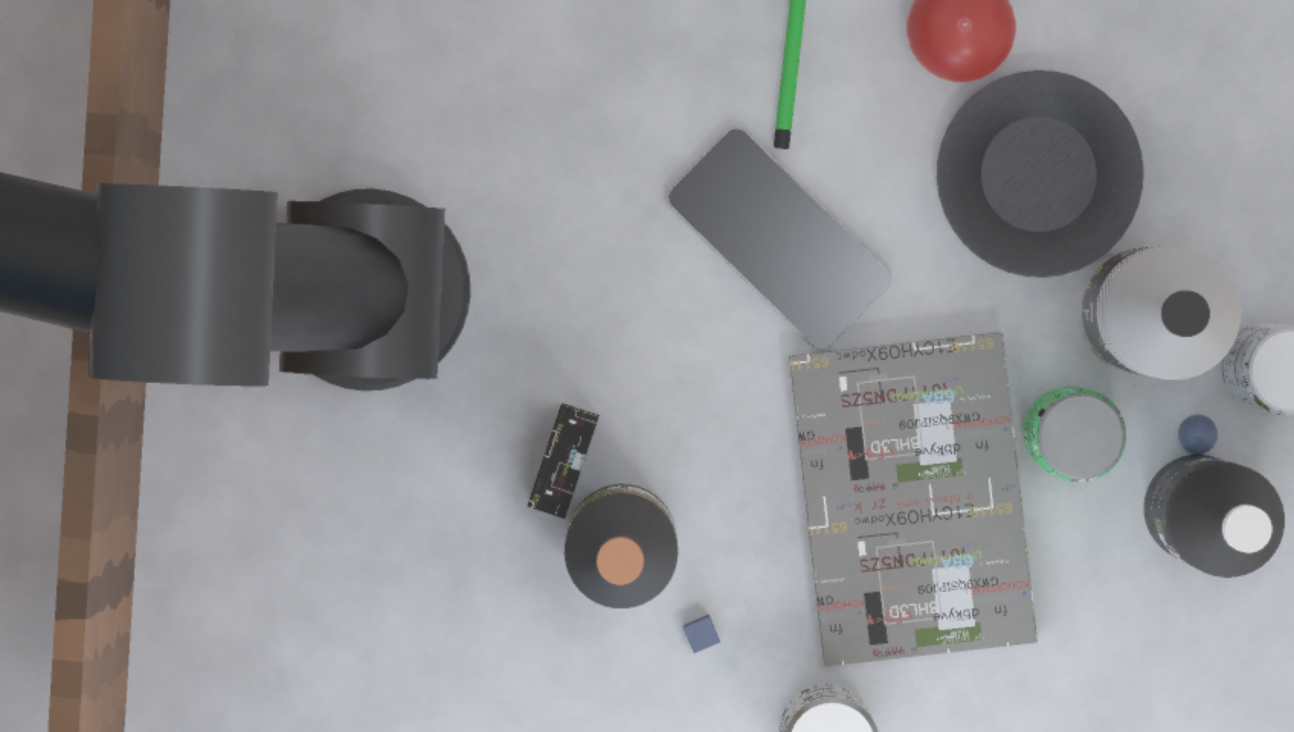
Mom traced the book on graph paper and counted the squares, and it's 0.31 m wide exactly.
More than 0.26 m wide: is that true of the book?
yes
